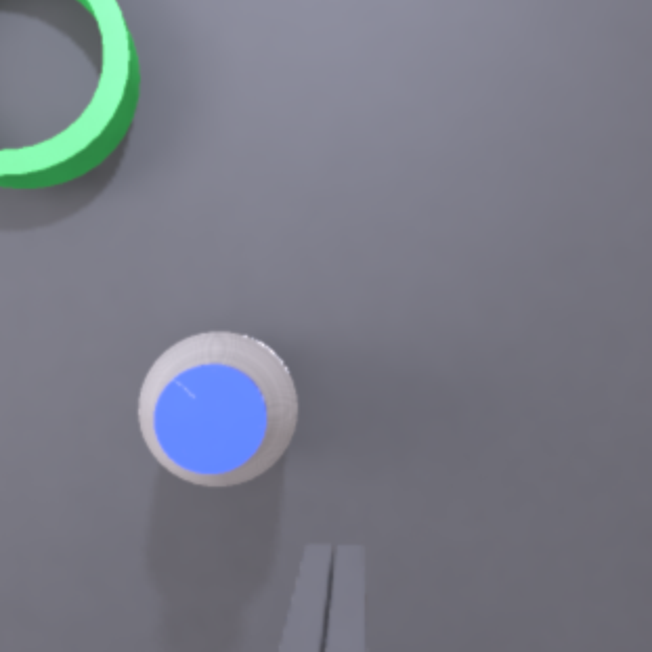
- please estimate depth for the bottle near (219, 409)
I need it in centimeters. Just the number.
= 20
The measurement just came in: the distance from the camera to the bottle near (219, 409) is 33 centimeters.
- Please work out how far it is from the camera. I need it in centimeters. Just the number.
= 33
